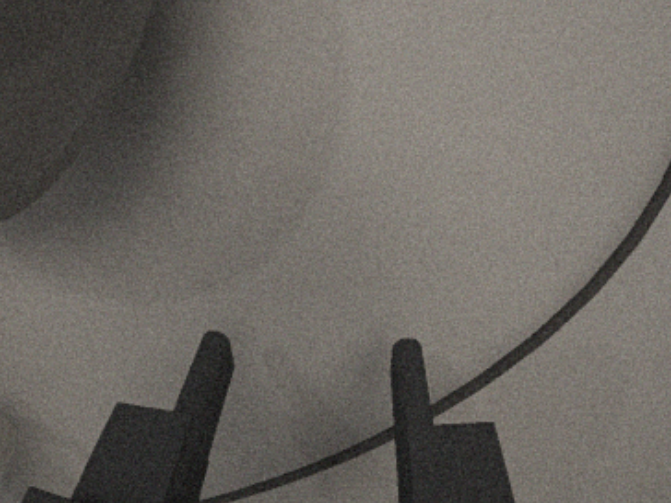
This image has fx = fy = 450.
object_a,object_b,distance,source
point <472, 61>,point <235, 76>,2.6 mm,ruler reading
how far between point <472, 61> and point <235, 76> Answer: It looks closer to 53 mm, so I'd double-check that 2.6 mm.
